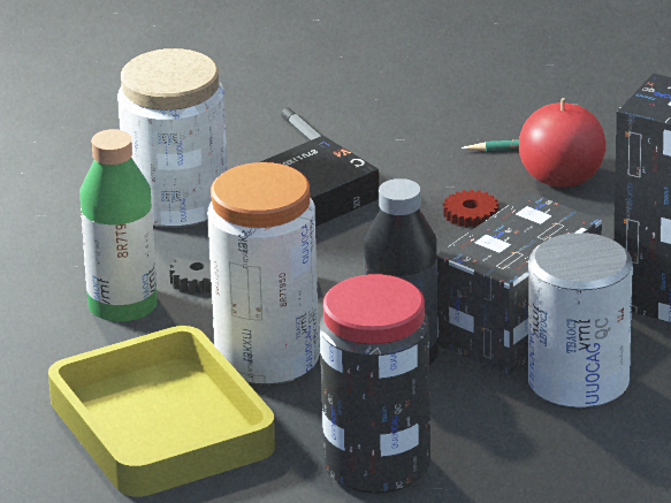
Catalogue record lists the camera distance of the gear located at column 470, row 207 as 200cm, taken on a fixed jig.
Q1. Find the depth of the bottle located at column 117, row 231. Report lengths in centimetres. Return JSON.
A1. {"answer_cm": 188}

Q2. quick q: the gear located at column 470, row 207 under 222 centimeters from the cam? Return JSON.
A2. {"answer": true}

